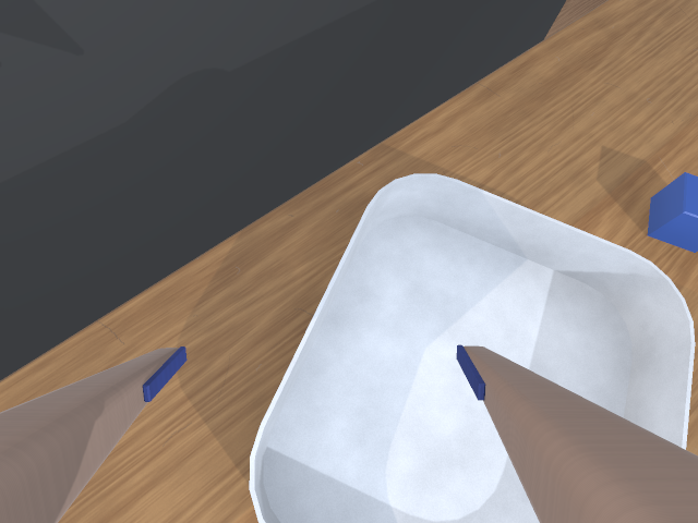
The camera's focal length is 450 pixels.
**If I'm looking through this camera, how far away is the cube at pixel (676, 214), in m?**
0.332 m.

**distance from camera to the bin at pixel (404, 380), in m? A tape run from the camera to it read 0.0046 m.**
About 0.292 m, going by the photo. Is 0.0046 m a typo?

